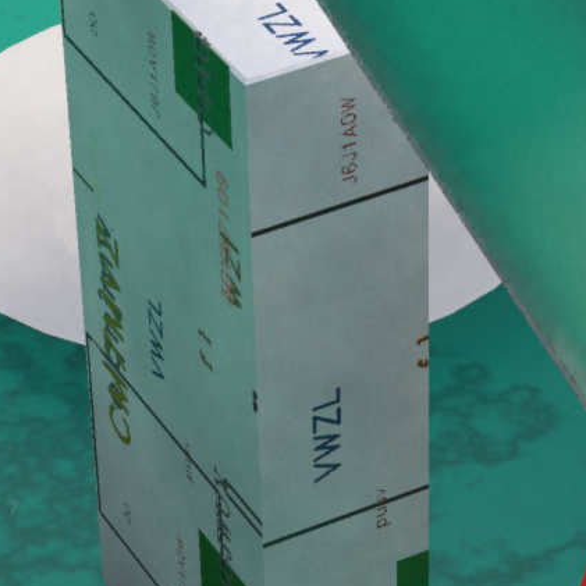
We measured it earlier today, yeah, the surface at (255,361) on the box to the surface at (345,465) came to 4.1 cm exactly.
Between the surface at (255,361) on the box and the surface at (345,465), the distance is 4.1 cm.
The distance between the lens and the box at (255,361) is 70.4 cm.
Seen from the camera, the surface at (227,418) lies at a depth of 72.9 cm.
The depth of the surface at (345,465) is 73.2 cm.
